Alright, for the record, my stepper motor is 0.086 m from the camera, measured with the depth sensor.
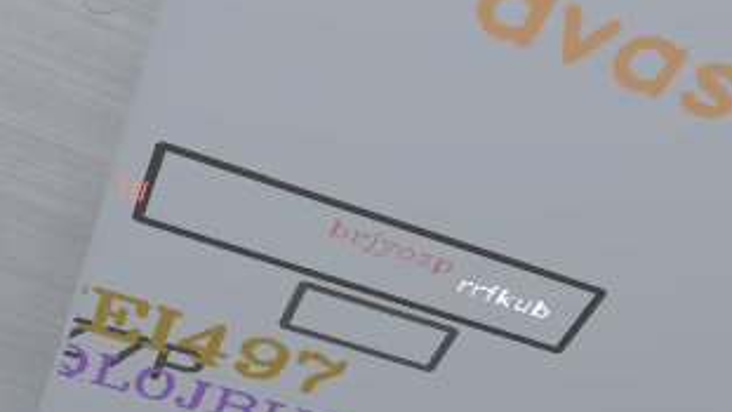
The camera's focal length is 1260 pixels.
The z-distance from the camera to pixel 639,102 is 0.14 m.
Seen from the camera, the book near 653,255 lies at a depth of 0.157 m.
